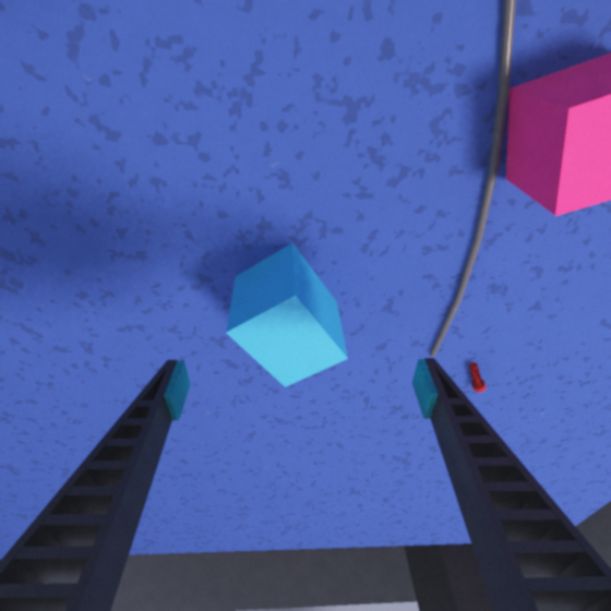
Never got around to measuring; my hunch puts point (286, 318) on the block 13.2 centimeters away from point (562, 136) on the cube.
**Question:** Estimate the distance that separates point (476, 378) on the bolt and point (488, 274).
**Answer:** 7.1 centimeters or so.

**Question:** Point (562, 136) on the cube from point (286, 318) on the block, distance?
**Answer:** Roughly 10.1 centimeters.

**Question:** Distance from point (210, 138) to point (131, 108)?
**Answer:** roughly 2.6 centimeters

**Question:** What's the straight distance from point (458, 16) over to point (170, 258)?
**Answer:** It's about 13.4 centimeters.

